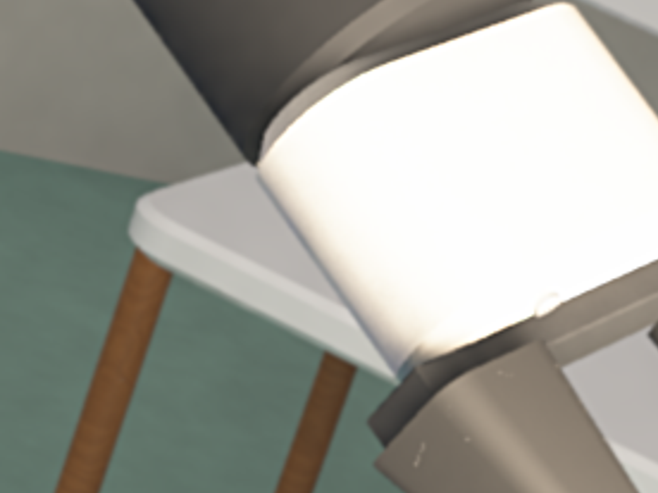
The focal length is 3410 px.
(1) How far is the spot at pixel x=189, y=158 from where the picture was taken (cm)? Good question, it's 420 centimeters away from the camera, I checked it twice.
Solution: 420 centimeters.
